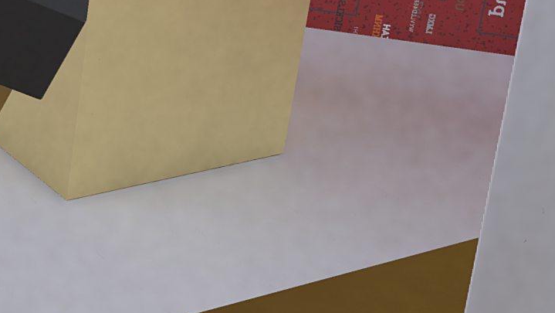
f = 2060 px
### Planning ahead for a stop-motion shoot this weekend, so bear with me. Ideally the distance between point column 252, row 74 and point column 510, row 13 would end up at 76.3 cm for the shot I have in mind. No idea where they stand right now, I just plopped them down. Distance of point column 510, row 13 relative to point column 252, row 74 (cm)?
69.6 cm

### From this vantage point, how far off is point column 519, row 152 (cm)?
61.5 cm

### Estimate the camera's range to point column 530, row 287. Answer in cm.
62.2 cm

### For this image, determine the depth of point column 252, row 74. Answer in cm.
281.3 cm

